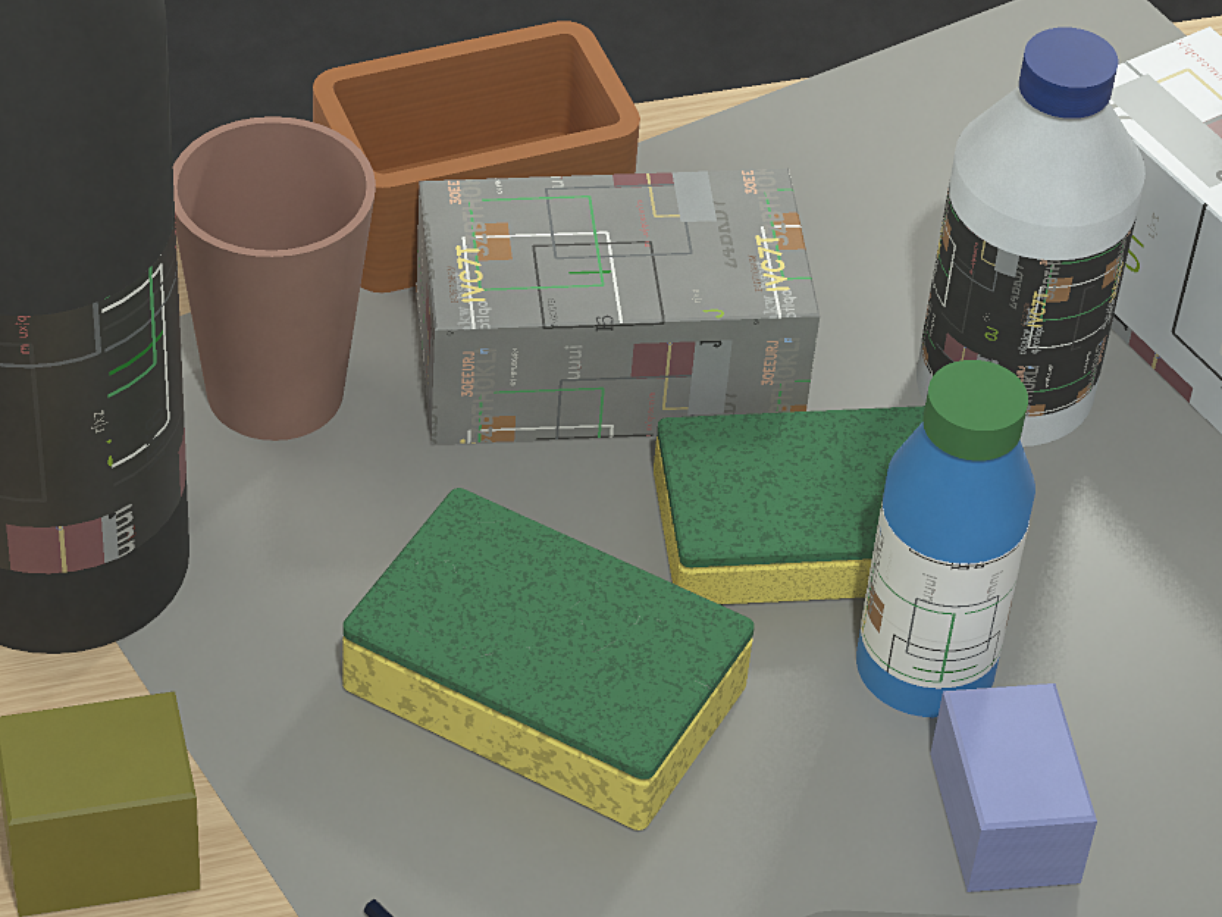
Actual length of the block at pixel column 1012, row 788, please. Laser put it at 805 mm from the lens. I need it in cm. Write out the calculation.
Distance = 80.5 cm (your figure)
Edge pixels: (987, 688), (1039, 884)
Span in pixels = √((1039 − 987)² + (884 − 688)²) = 203 px
Focal length ≈ 3480 px
Physical span = distance × span in pixels / focal length = 80.5 × 203 / 3480 = 4.7 cm
